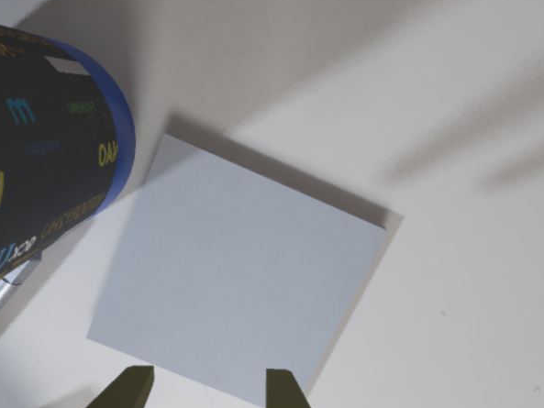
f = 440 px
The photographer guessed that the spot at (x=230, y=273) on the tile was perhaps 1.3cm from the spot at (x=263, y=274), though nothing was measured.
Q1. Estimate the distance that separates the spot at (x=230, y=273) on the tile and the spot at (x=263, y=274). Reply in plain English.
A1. I get 1cm.

